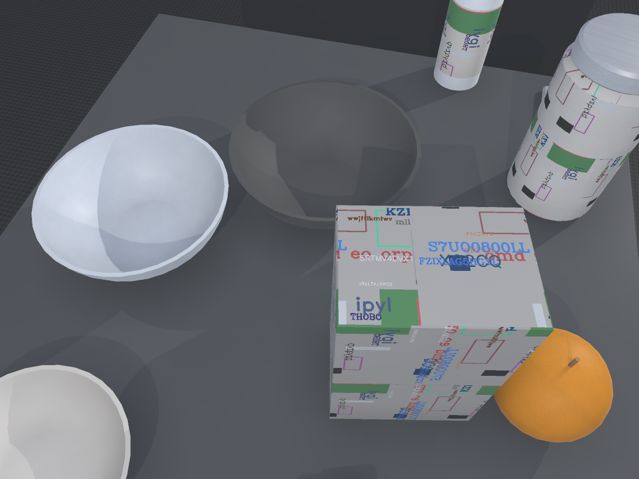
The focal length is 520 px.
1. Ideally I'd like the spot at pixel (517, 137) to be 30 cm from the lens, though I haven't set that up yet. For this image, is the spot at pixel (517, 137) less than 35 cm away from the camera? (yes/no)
No
